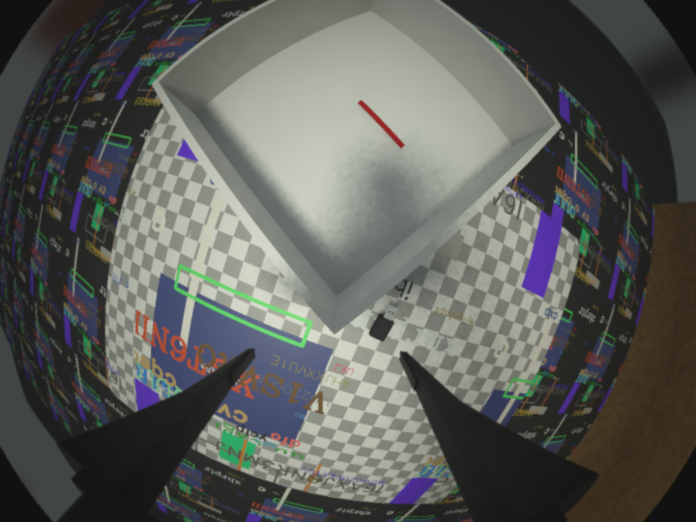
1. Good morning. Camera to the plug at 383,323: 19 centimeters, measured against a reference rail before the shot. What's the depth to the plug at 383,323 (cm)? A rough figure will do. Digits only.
19
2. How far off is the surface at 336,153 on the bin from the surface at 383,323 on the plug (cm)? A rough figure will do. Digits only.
14
